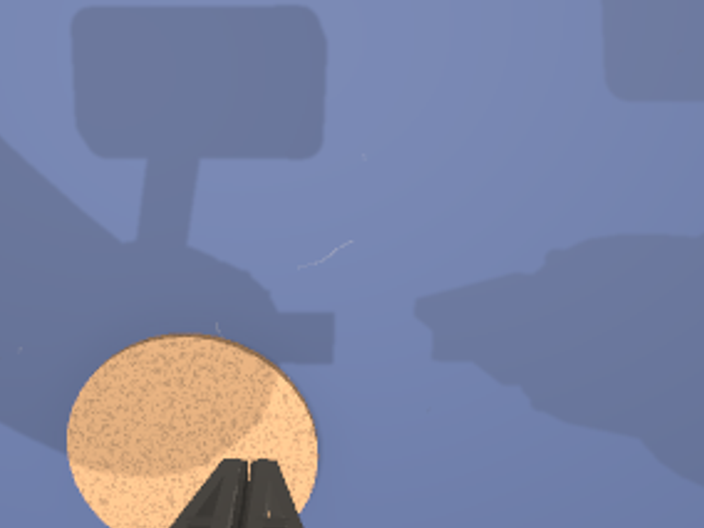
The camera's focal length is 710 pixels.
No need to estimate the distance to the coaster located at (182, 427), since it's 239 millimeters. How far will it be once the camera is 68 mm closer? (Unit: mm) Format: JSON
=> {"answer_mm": 171}
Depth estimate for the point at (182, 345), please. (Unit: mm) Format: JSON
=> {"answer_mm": 230}
